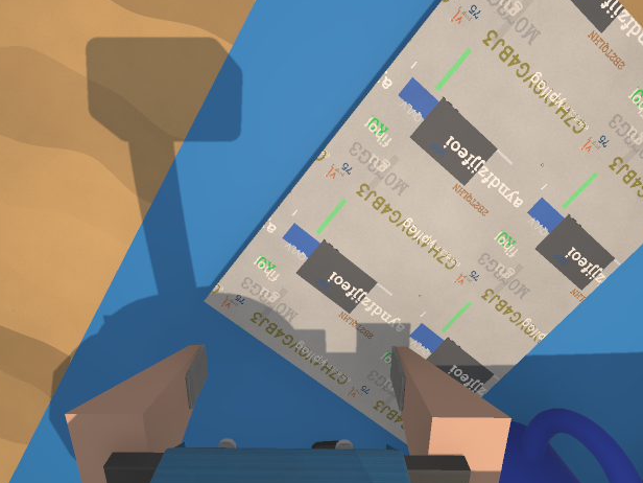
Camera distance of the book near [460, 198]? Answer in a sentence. The book near [460, 198] sits about 0.158 m away.
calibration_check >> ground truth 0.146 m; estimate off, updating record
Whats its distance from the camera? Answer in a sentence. That's 0.146 m.
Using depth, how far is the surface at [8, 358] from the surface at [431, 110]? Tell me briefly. 0.218 m
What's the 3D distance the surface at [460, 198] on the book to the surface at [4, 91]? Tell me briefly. Straight line: 0.185 m.
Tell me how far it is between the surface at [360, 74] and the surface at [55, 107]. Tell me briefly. 0.121 m
